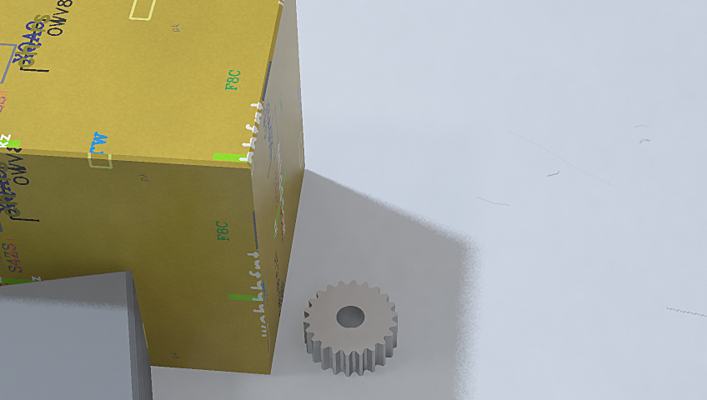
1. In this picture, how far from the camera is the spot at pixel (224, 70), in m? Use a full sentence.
The spot at pixel (224, 70) has a depth from the camera of 0.321 metres.
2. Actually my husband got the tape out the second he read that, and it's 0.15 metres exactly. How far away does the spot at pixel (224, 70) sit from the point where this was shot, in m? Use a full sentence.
The spot at pixel (224, 70) is at a depth of 0.15 metres.
